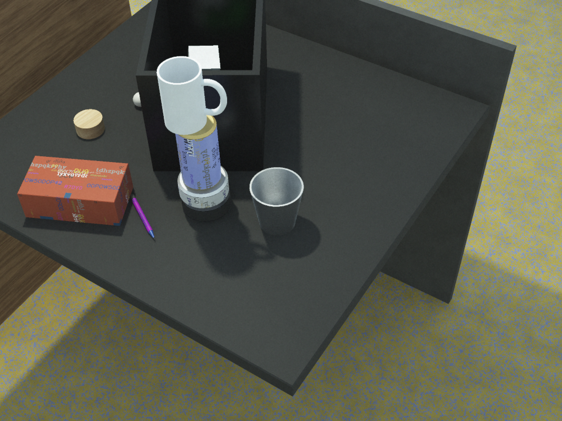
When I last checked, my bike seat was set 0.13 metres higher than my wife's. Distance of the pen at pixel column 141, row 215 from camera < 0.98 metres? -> No.
